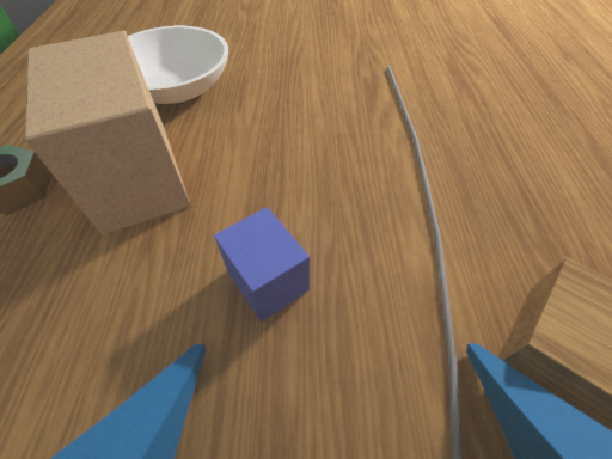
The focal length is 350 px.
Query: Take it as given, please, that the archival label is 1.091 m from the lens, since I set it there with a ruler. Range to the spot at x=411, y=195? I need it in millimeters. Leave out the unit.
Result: 188
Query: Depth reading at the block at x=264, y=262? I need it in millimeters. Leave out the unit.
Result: 130
